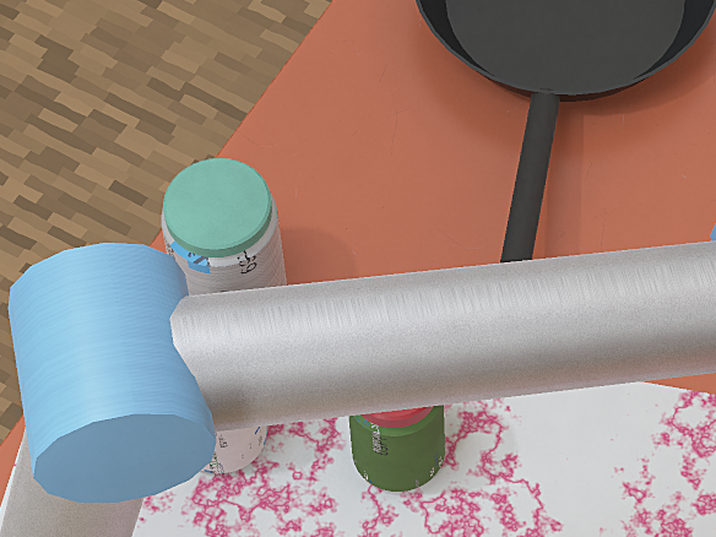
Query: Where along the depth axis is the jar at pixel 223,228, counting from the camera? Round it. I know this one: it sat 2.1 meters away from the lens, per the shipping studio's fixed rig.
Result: The camera is 2.1 meters from the jar at pixel 223,228.
